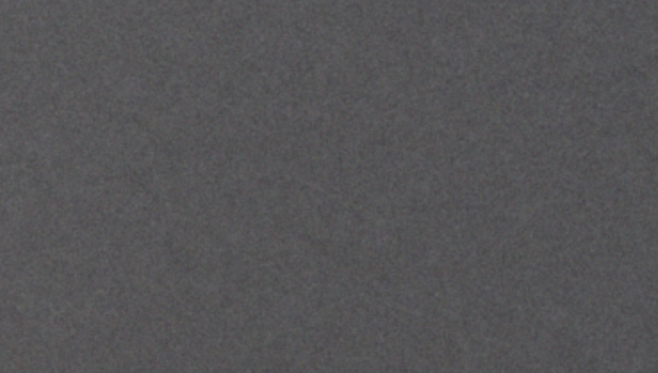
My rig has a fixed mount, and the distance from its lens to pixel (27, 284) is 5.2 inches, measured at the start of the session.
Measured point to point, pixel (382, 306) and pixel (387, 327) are 0.1 inches apart.
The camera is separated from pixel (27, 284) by 5.2 inches.
